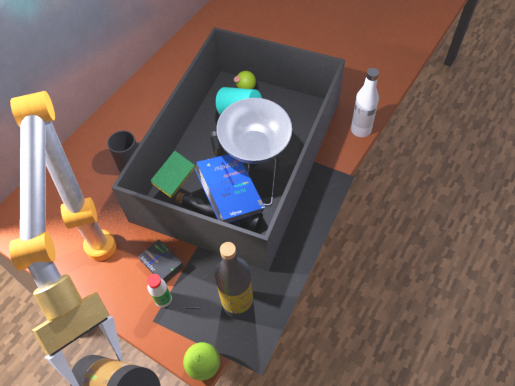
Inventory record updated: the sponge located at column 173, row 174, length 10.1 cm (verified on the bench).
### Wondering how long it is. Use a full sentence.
Along its longest axis, the sponge located at column 173, row 174 measures 10.1 cm.

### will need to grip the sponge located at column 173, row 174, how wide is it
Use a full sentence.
The sponge located at column 173, row 174 measures 6.8 cm across.

